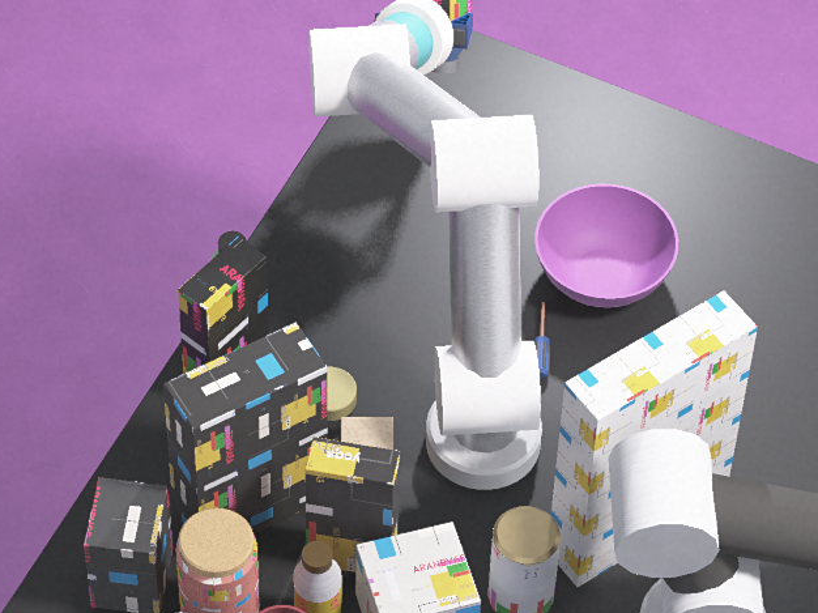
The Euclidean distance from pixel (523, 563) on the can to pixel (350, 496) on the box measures 0.18 meters.
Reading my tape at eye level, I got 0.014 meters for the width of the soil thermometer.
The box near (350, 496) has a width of 0.09 meters.
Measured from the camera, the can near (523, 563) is 3.12 meters away.
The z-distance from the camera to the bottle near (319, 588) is 3.13 meters.
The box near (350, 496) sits 3.14 meters from the camera.
